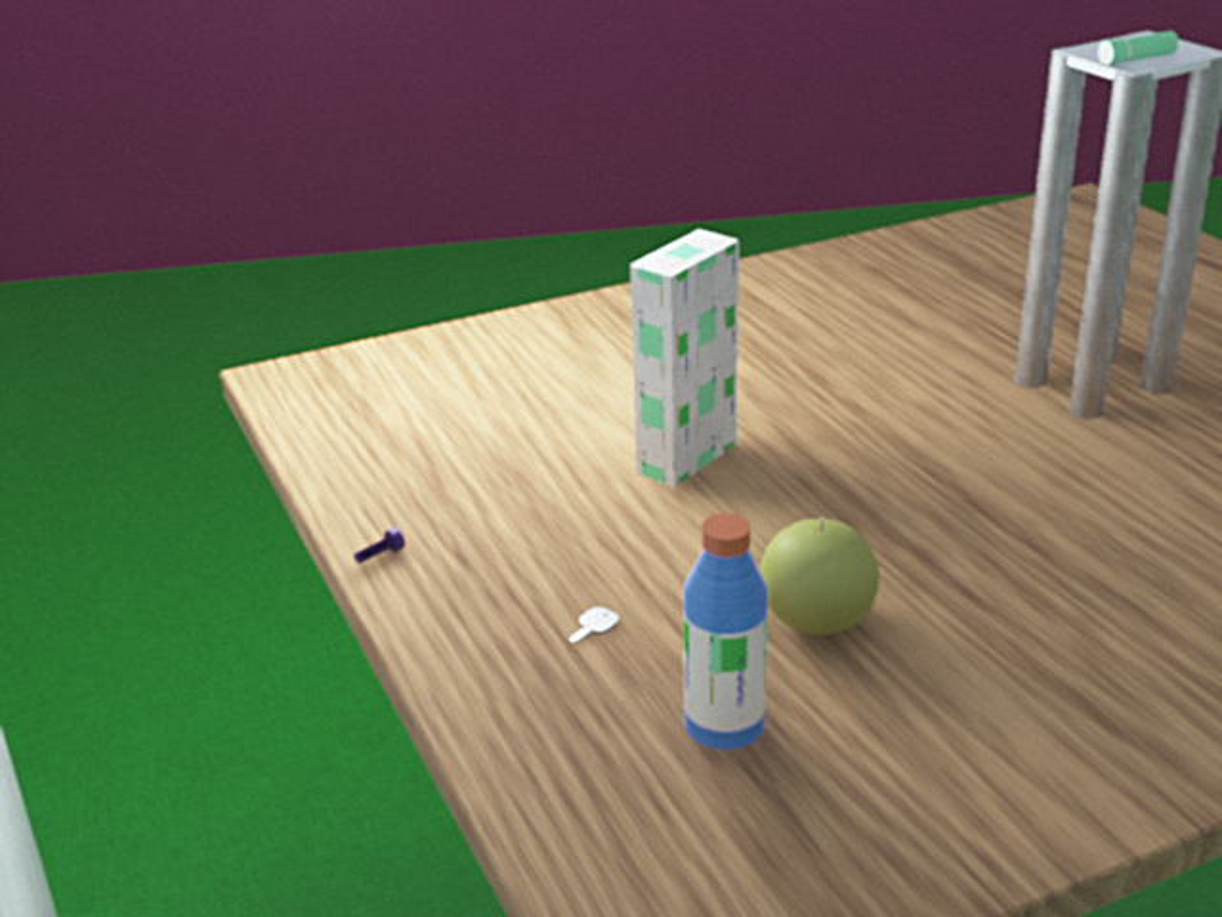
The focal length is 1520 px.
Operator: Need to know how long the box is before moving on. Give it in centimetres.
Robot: 20
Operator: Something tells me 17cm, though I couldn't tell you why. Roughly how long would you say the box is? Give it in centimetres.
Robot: 20
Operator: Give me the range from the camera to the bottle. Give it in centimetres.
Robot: 94.3
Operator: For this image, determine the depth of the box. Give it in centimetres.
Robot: 122.5
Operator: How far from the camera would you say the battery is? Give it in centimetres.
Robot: 122.4
